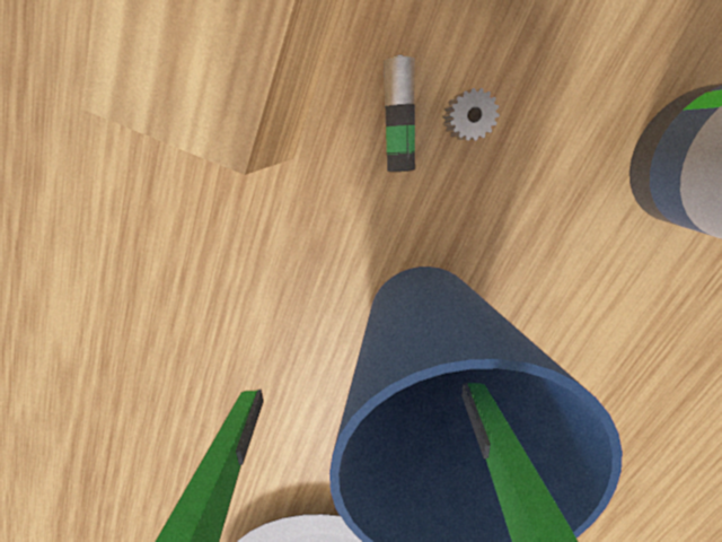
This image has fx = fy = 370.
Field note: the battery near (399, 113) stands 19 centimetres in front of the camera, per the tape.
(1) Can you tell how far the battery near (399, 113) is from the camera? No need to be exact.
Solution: 19 centimetres.
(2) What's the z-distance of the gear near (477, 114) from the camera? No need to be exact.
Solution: 19 centimetres.
